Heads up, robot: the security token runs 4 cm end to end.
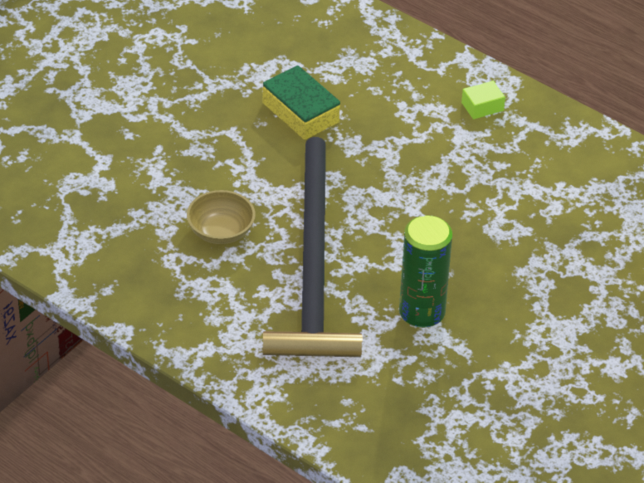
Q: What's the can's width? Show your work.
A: Distance from the camera ~ 259.1 cm
Endpoints: (402, 269), (448, 273)
Apparent span = sqrt((448 - 402)**2 + (273 - 269)**2) = 46 px
Focal length ~ 2340 px
Physical span = distance from the camera * apparent span / focal length = 259.1 * 46 / 2340 = 5.1 cm
